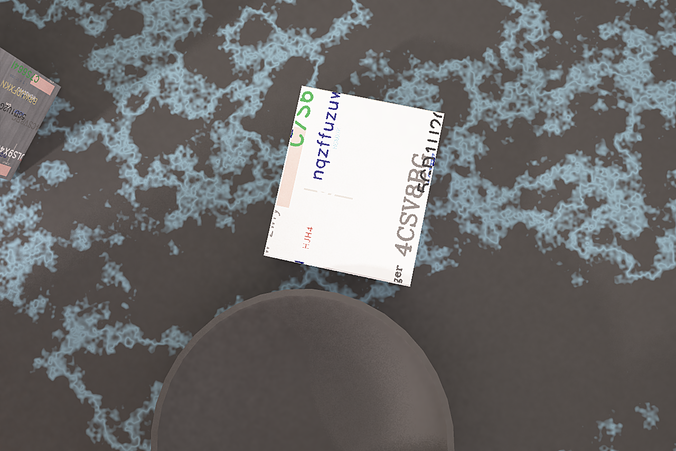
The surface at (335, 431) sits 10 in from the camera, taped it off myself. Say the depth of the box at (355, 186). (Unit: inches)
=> About 9.6 in.
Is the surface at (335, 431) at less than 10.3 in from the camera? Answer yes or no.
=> Yes.
